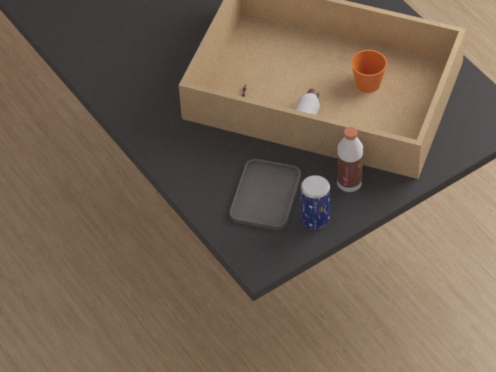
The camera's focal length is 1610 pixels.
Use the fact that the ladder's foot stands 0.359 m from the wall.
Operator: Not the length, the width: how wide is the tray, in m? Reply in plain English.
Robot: My estimate is 0.14 m.
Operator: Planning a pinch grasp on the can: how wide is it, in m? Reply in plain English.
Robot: Probably around 0.06 m.
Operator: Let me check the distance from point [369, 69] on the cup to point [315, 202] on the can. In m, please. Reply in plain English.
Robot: Looks like 0.51 m.
